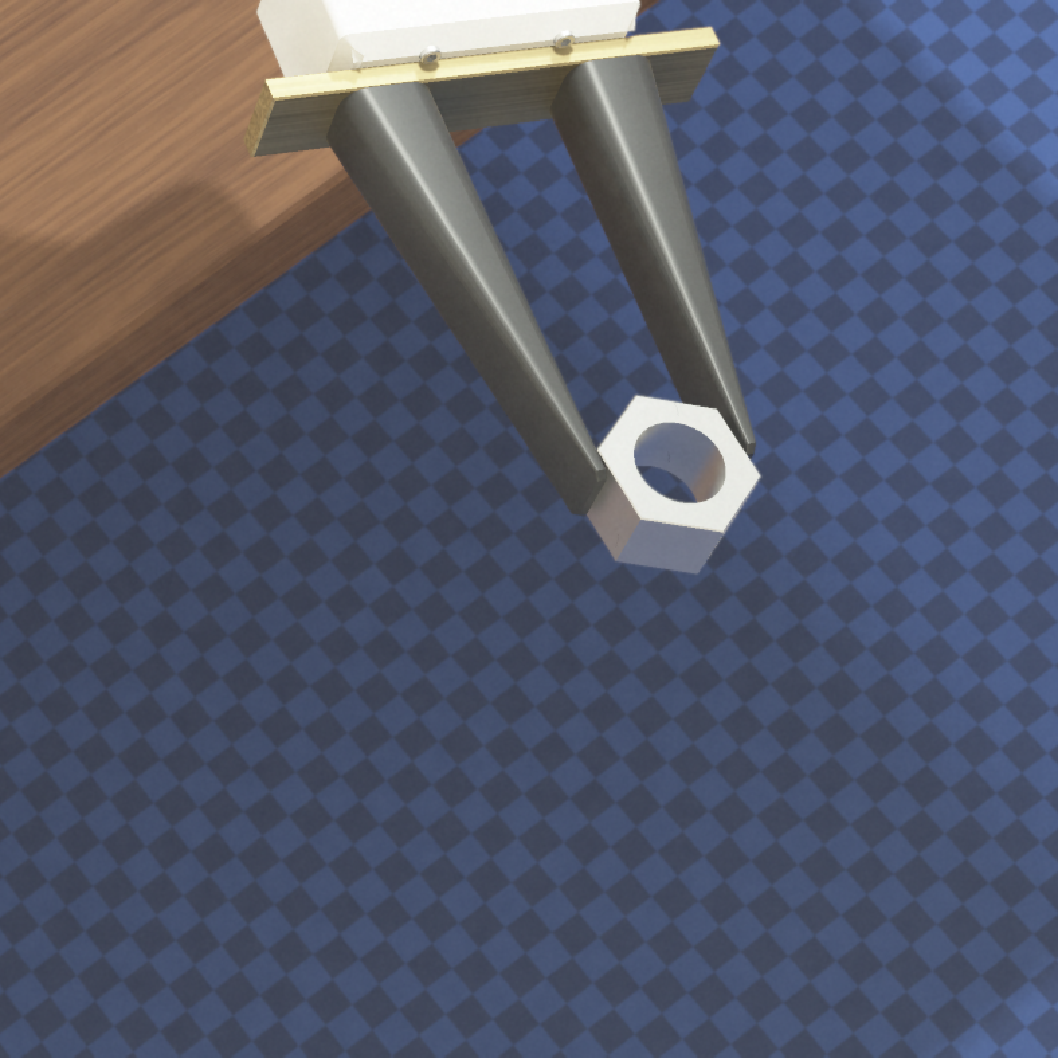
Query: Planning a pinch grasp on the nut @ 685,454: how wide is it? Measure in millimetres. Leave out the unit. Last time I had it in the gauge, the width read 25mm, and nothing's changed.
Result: 25
